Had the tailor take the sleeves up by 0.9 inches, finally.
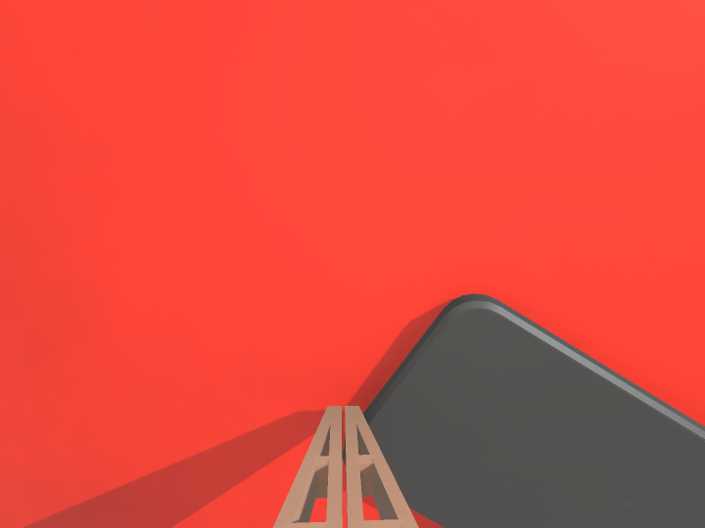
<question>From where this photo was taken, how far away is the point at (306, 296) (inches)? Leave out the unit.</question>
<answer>5.2</answer>
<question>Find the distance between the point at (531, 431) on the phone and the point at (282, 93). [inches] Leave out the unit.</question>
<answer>4.8</answer>
